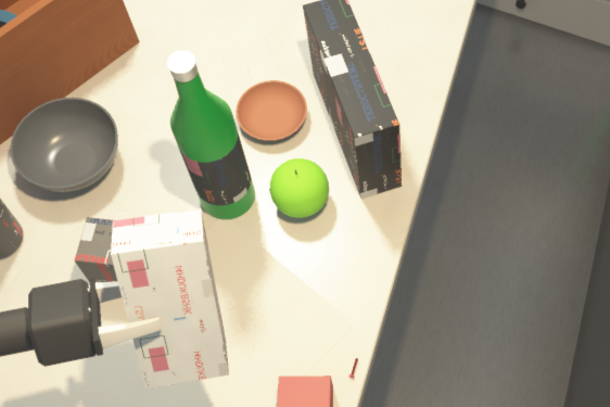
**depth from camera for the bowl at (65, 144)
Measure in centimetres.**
143.2

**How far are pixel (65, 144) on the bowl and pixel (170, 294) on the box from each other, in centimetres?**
55.8

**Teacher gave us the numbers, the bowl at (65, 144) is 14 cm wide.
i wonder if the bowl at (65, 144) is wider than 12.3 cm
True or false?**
true

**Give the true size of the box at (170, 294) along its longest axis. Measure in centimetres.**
17.6

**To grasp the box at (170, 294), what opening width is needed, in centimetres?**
8.6

